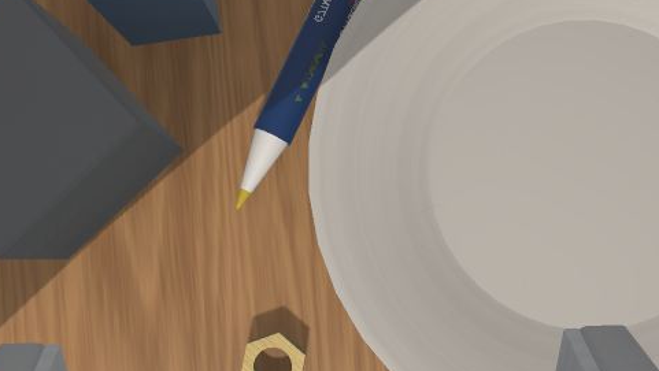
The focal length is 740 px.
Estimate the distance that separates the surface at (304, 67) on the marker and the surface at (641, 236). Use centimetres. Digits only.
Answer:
12.3
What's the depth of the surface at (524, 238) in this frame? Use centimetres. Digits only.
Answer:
24.4
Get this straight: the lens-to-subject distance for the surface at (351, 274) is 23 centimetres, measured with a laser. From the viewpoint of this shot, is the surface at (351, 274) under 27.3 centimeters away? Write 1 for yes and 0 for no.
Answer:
1
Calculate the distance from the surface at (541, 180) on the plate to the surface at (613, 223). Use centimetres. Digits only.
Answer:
2.7
